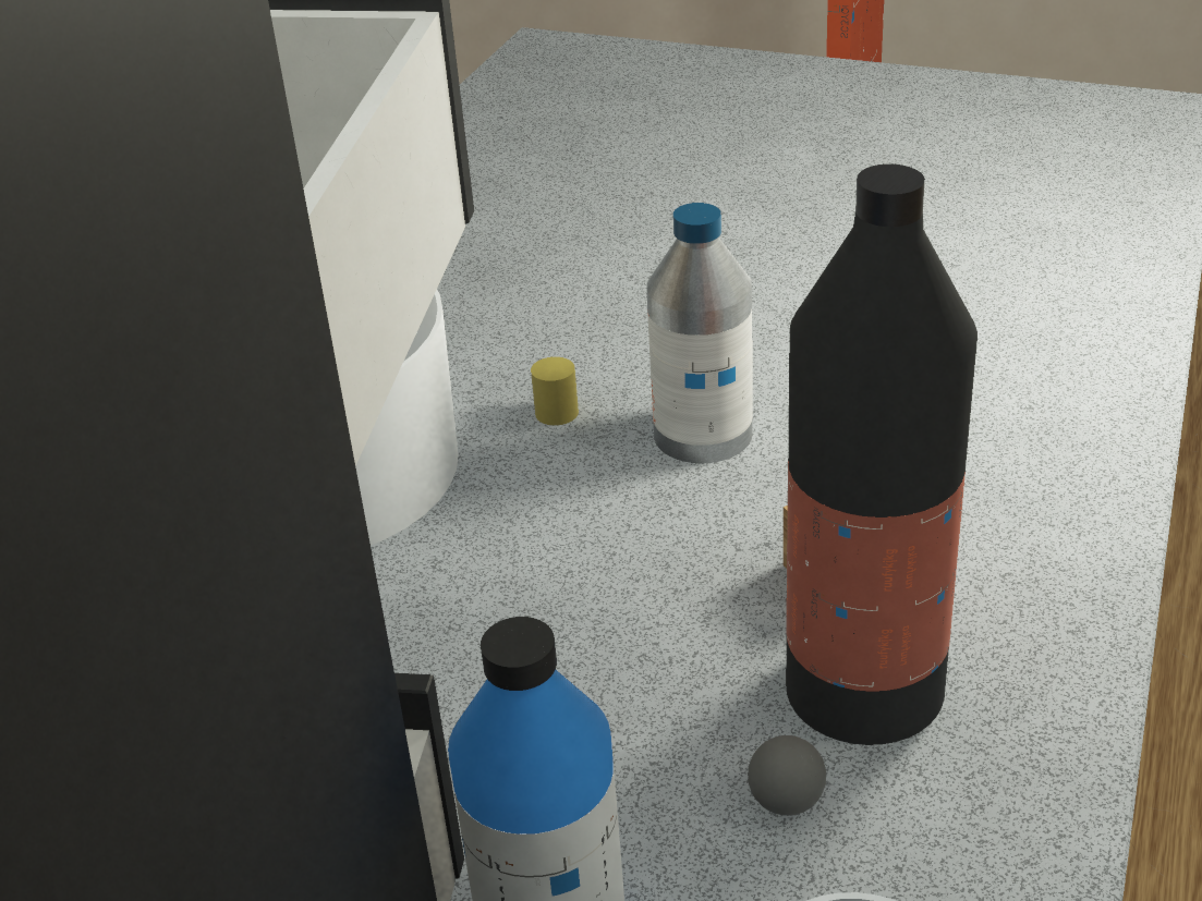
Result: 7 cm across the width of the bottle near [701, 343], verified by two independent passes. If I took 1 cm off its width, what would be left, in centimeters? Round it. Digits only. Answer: 6
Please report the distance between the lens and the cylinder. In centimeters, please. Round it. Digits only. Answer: 115
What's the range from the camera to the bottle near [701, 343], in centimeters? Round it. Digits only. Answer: 107
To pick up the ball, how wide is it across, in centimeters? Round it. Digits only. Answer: 4
